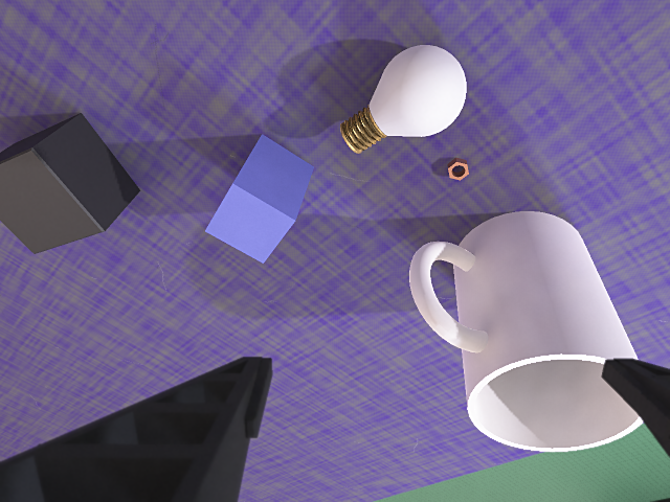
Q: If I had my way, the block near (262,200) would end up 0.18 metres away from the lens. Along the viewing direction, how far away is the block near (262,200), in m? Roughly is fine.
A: 0.21
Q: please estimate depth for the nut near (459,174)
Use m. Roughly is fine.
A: 0.24
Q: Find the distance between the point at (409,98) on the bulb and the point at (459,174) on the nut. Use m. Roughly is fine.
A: 0.07
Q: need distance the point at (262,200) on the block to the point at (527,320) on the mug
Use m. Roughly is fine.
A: 0.13
